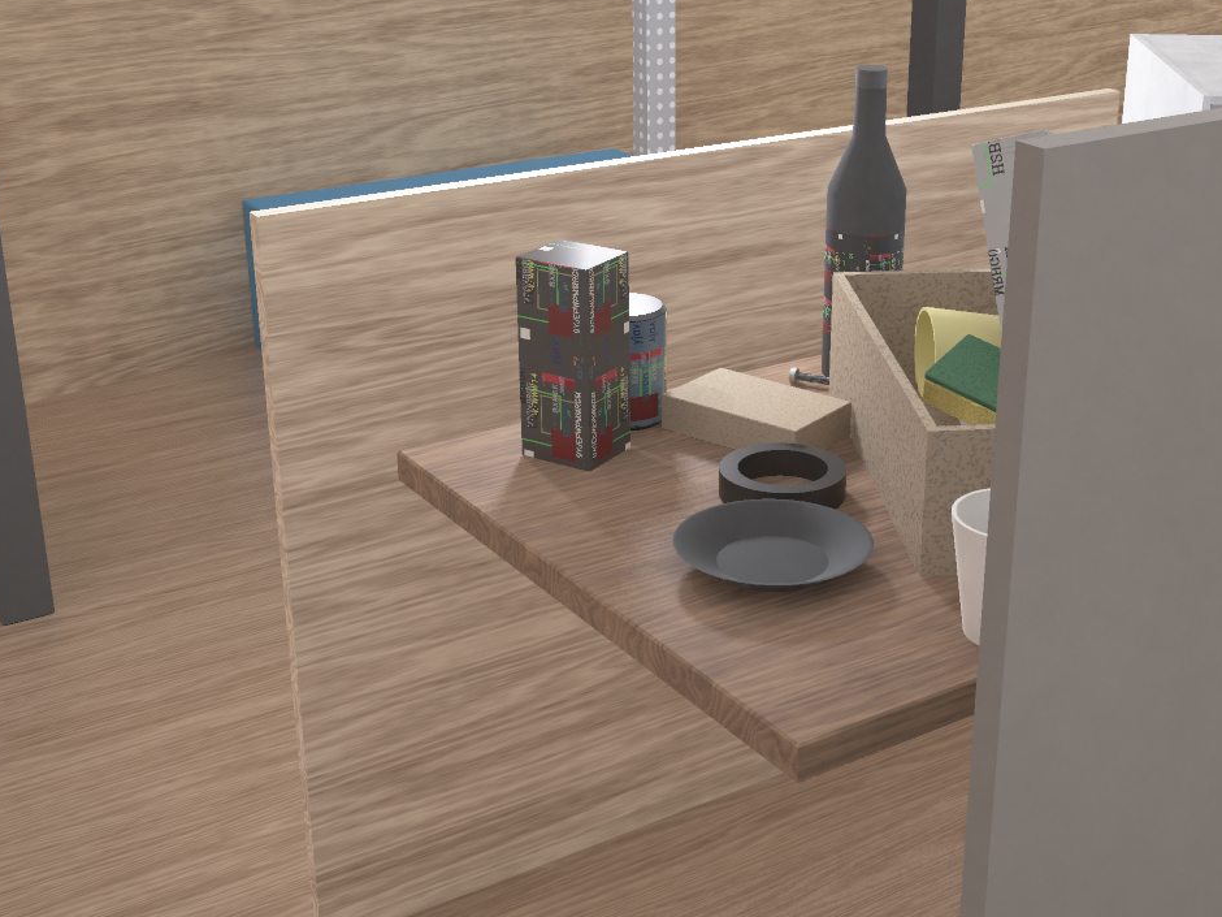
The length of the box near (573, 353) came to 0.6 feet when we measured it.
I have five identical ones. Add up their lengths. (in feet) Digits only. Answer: 3
